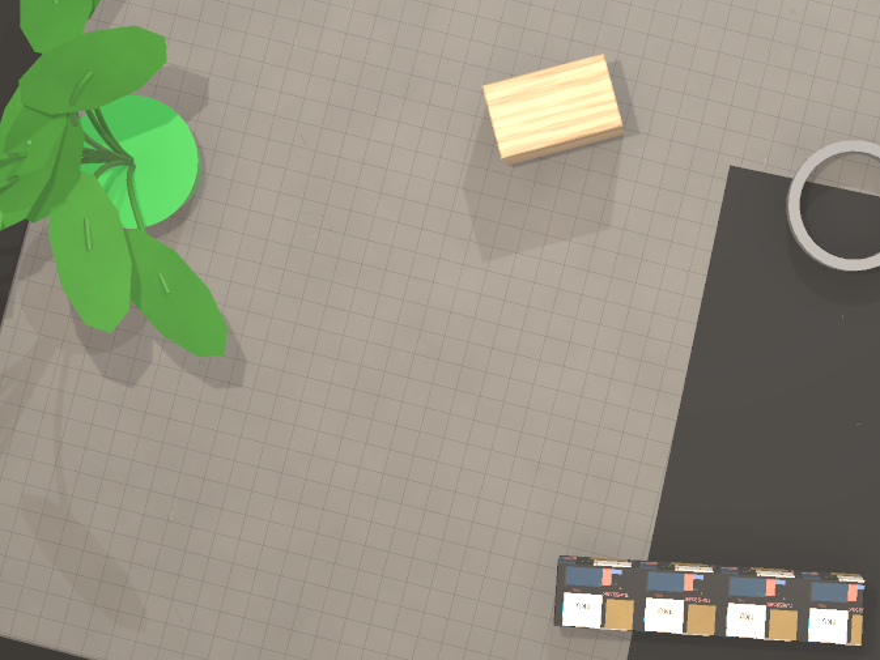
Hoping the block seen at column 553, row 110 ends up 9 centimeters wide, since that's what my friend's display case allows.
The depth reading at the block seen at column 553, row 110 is 147 centimeters.
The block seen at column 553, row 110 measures 6 centimeters across.
